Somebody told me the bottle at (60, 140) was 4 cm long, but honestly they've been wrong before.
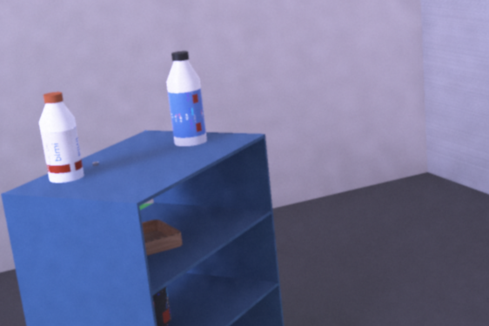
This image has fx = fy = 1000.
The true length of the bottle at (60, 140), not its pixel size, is 15 cm.
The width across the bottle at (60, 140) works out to 5 cm.
